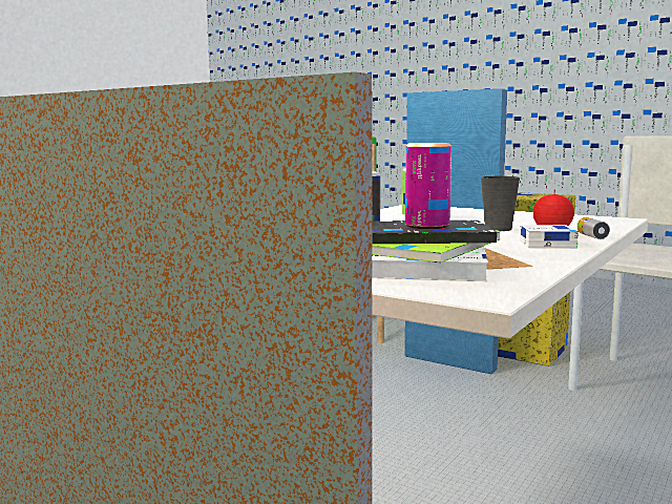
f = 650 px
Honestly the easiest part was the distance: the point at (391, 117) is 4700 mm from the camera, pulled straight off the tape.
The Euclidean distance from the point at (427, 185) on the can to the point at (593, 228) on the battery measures 401 mm.
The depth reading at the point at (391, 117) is 4700 mm.
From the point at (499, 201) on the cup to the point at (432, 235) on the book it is 391 mm.
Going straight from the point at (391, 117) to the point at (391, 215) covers 3335 mm.
